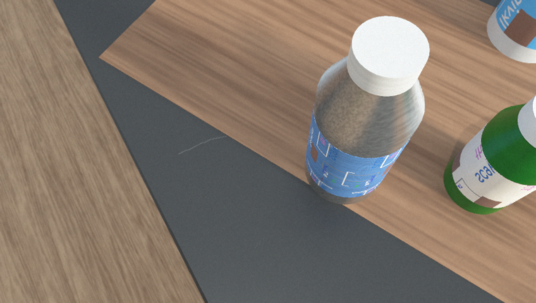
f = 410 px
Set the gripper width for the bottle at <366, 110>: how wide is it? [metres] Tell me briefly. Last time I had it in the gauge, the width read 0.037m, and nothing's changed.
0.037m
